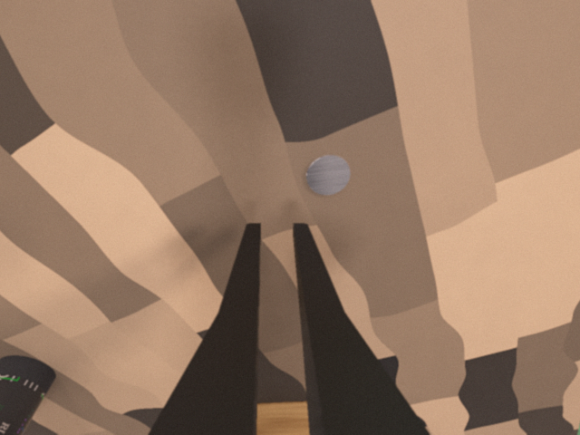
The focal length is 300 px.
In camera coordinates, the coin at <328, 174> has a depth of 5.8 inches.
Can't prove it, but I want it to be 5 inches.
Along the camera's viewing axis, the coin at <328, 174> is 5.8 inches out.
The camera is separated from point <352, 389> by 2.6 inches.
